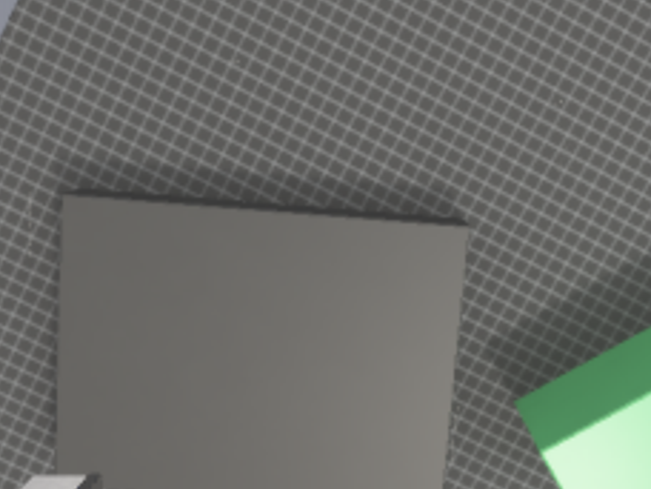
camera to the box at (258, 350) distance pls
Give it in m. 0.441
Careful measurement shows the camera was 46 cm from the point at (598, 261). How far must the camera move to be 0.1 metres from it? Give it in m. 0.36
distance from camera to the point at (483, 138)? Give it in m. 0.451
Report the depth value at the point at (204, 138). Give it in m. 0.458
